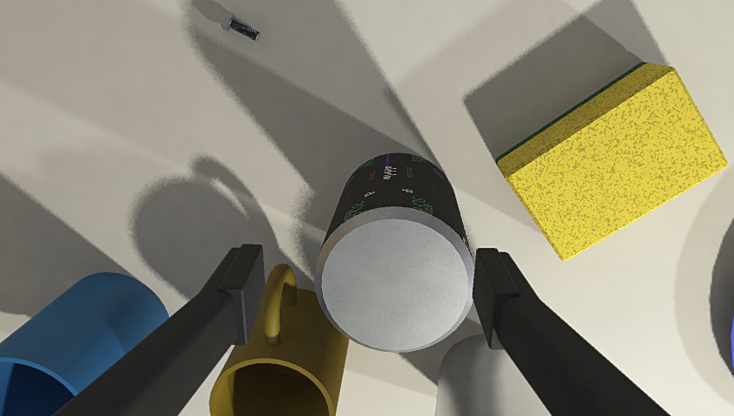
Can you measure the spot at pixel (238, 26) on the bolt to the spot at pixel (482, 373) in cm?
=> Around 25 cm
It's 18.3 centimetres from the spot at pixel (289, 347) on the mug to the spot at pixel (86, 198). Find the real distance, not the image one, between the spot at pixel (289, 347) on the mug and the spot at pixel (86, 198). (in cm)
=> 18.3 cm
